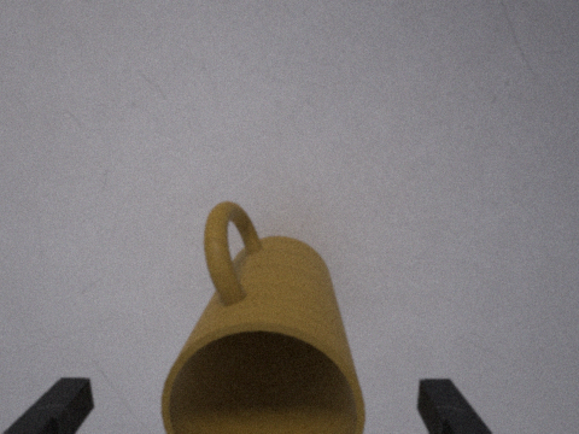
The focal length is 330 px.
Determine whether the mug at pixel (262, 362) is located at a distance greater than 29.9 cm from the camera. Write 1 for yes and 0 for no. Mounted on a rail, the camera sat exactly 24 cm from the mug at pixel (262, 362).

0

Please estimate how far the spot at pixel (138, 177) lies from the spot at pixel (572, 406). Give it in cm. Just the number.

41.9

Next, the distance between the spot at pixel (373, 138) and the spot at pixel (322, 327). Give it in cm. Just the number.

15.7

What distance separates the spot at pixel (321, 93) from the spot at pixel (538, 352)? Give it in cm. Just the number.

28.1

